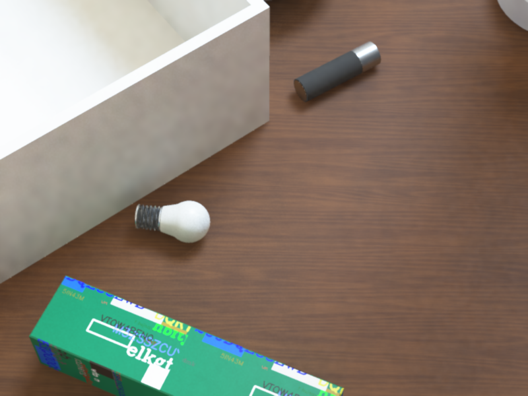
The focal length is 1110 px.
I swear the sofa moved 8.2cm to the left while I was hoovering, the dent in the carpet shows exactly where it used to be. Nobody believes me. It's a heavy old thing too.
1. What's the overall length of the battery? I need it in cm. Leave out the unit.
6.7
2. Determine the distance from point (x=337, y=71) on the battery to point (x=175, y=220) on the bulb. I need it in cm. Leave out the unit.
16.9
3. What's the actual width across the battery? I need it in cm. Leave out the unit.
1.8
